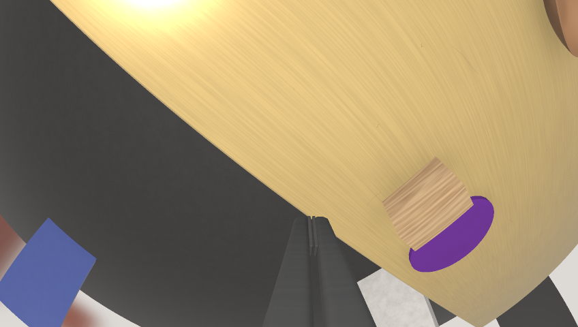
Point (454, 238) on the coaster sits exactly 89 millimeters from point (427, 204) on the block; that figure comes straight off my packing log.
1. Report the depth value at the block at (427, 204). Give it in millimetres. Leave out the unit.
102
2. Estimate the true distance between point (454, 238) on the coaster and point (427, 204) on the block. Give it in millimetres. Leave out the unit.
89
